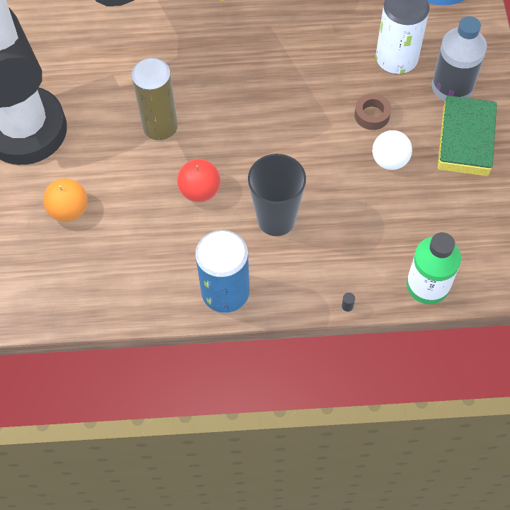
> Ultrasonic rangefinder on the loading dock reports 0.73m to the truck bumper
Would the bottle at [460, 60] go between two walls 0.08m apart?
Yes
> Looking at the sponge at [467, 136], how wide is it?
Around 0.08m
